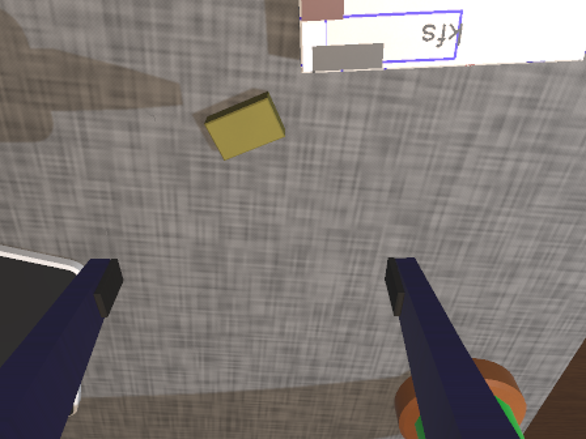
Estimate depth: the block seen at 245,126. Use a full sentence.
The camera sees the block seen at 245,126 at a depth of 21 centimeters.
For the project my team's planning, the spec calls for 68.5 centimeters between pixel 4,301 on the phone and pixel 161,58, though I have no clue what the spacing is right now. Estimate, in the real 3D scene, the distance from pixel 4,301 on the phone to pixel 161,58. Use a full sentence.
The 3D distance between pixel 4,301 on the phone and pixel 161,58 comes to 18 centimeters.
